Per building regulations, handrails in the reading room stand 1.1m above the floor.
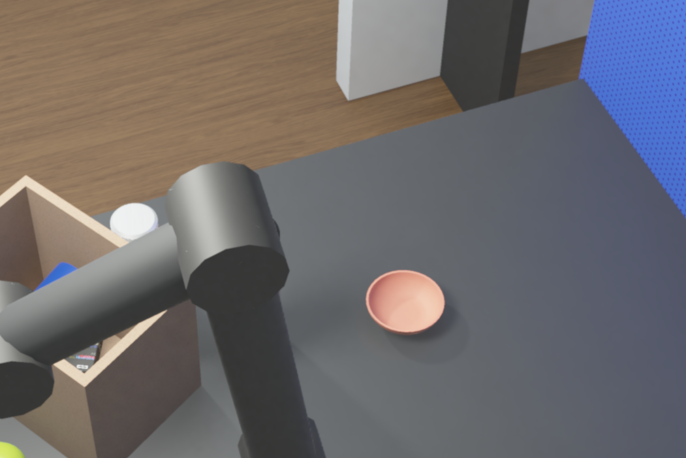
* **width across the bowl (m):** 0.11
